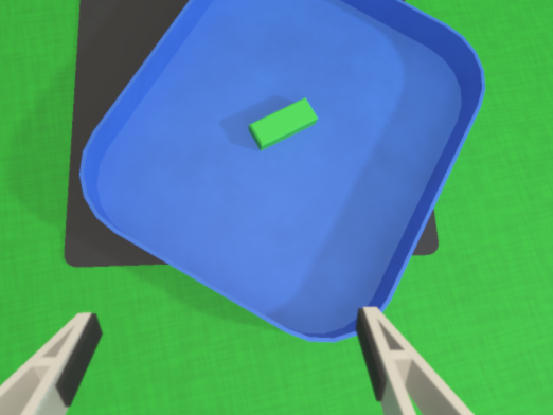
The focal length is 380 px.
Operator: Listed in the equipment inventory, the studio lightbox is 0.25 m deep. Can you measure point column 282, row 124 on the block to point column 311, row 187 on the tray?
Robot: Close to 0.059 m.
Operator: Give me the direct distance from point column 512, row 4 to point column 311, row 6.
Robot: roughly 0.207 m
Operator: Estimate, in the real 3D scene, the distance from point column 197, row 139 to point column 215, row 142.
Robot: About 0.015 m apart.
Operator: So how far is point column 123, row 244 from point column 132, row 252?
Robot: roughly 0.01 m
